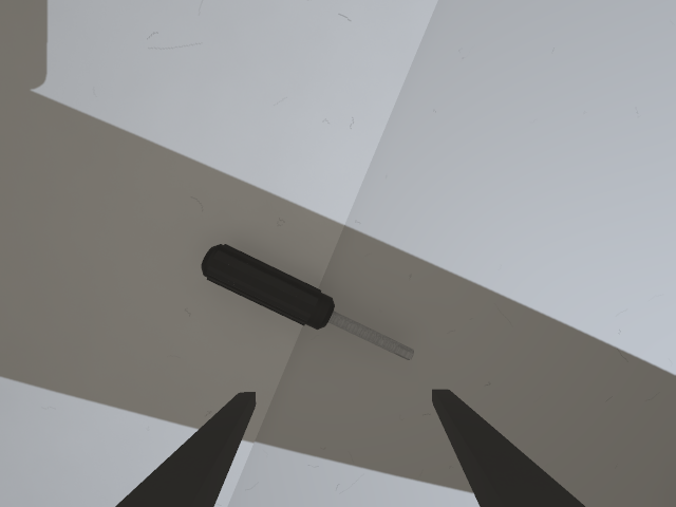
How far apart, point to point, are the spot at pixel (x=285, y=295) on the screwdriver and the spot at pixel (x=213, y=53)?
131 millimetres.
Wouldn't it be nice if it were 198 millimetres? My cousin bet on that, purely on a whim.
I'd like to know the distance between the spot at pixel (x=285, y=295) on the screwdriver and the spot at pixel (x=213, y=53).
131 millimetres.
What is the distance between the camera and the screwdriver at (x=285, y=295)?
183 millimetres.
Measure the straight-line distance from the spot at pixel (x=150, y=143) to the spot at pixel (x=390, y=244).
140 millimetres.
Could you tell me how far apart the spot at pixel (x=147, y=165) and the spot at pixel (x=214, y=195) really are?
39 millimetres.
